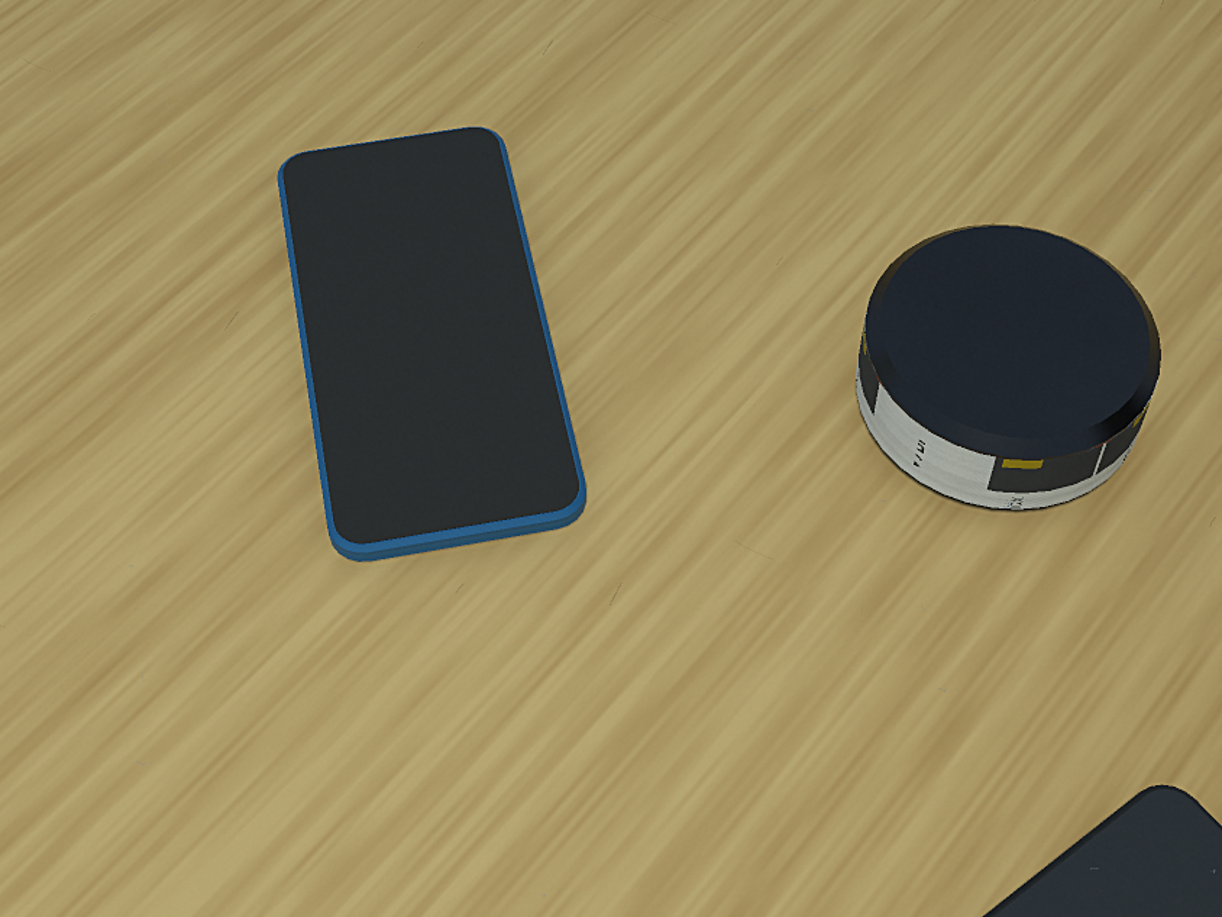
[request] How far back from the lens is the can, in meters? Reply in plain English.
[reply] Measured from the camera, the can is 0.58 metres away.
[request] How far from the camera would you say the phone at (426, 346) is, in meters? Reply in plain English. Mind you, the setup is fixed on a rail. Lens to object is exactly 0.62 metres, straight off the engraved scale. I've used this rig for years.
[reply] The camera depth at the phone at (426, 346) is 0.62 metres.
